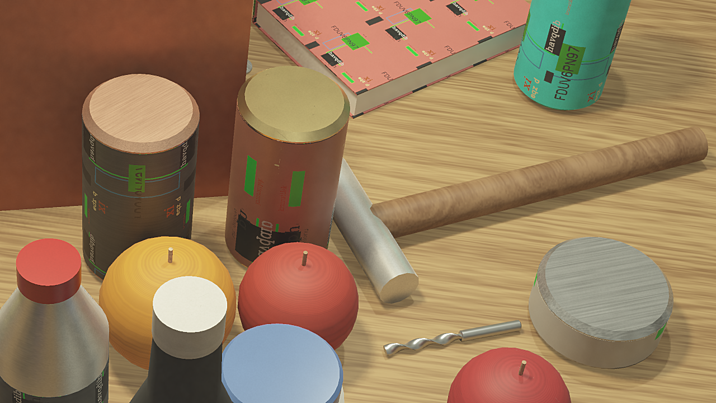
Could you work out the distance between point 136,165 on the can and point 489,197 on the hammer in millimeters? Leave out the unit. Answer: 253
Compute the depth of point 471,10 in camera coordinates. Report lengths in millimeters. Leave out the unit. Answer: 1120
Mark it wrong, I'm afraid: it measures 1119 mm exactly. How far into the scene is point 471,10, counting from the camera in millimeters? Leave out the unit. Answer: 1119
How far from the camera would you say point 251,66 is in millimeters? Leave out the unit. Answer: 1075
